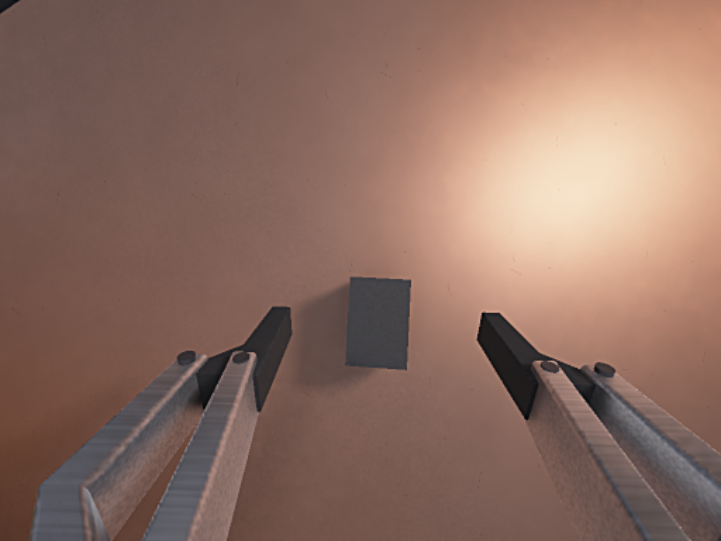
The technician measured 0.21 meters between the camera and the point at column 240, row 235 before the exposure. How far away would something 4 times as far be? It works out to 0.84 meters.
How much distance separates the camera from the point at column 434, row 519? It's 0.191 meters away.
